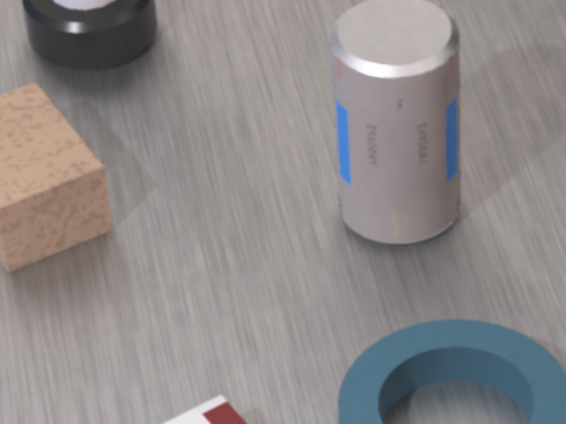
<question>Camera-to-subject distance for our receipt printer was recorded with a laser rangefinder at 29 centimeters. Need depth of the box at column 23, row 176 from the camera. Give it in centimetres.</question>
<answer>about 133 centimeters</answer>
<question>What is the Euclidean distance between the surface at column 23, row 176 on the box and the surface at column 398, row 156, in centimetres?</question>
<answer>about 20 centimeters</answer>
